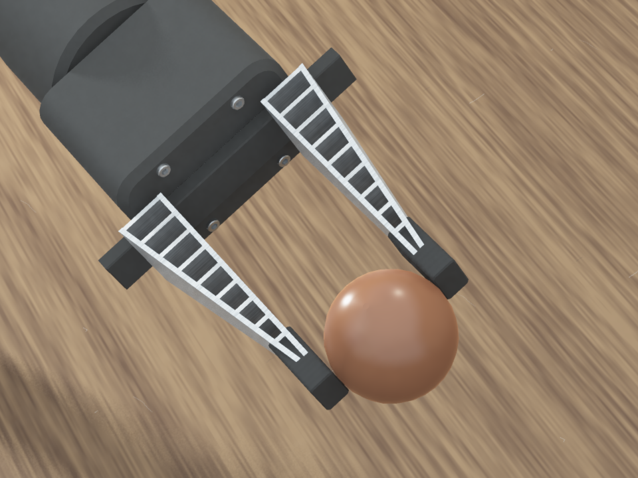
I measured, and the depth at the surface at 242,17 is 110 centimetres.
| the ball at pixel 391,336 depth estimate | 46.6 centimetres |
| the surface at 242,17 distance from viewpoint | 110 centimetres |
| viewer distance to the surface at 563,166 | 98.9 centimetres |
